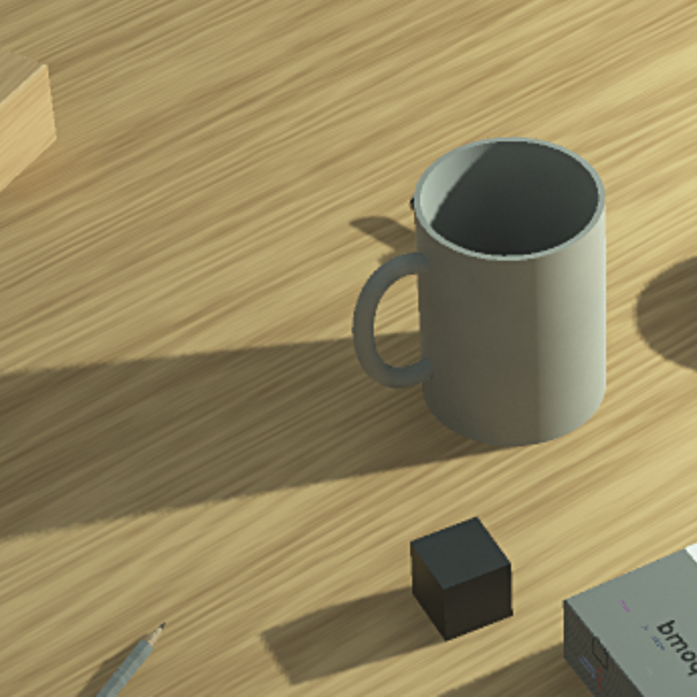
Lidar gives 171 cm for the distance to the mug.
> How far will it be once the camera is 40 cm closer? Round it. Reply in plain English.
That comes to 131 cm.
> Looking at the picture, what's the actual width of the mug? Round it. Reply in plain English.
11 cm
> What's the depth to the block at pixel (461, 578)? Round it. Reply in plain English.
That's 165 cm.
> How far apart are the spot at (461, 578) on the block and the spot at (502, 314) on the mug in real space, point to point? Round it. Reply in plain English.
13 cm
